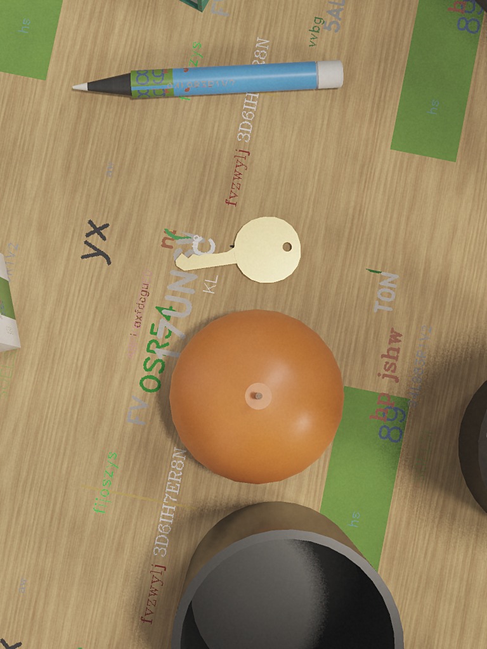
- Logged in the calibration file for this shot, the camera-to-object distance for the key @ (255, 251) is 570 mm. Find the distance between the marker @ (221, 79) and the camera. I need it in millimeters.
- The camera is 566 mm from the marker @ (221, 79).
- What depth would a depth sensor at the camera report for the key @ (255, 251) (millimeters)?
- The camera is 570 mm from the key @ (255, 251).
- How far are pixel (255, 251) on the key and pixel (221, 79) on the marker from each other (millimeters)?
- It comes to 85 mm.
